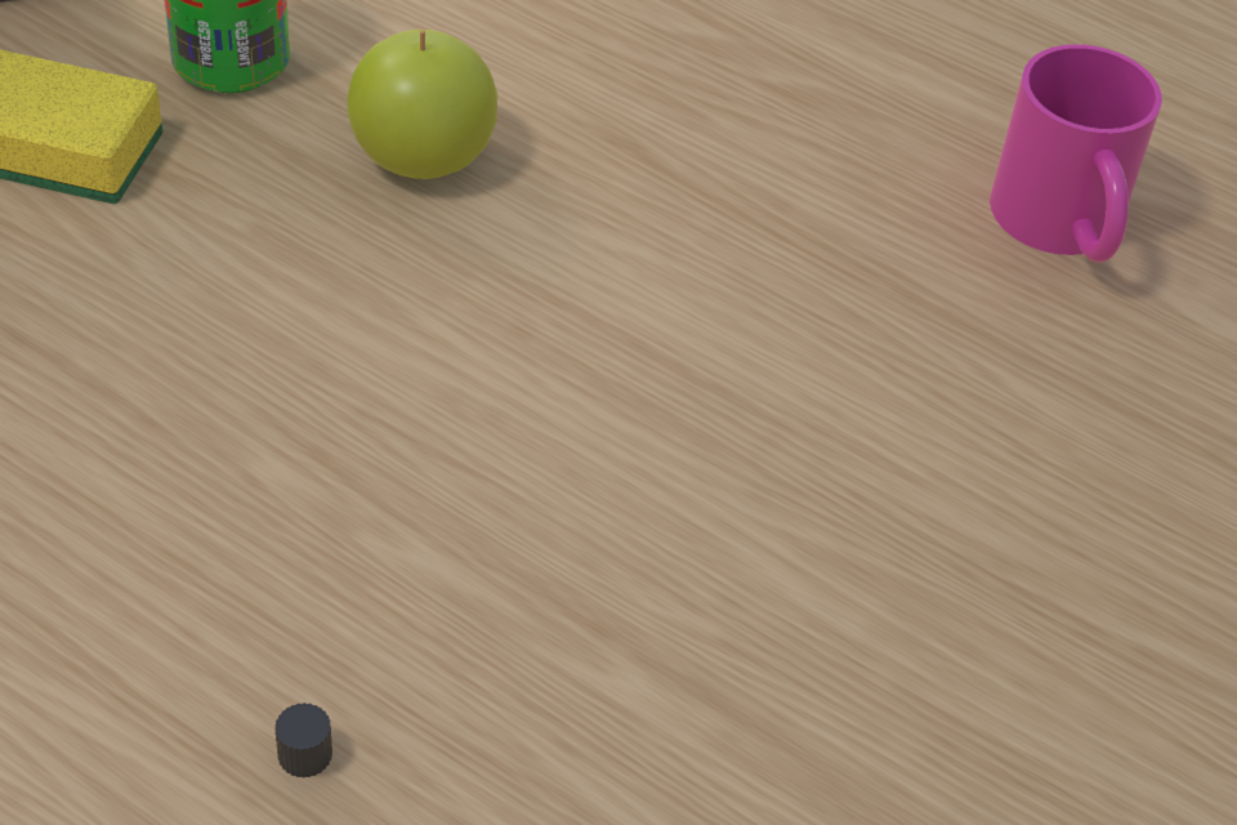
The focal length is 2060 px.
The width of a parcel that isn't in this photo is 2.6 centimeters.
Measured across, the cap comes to 2 centimeters.
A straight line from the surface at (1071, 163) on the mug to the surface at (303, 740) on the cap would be 45.1 centimeters long.
